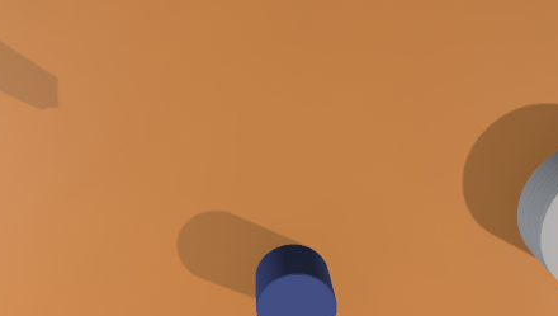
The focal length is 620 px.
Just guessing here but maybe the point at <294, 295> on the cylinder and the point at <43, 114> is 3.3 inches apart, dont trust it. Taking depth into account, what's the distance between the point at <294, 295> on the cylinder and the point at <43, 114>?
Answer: 4.2 inches
